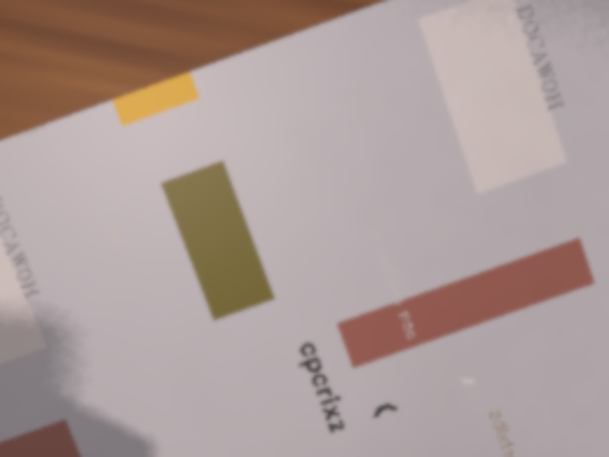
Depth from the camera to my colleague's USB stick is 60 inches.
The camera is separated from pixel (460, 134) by 6.9 inches.
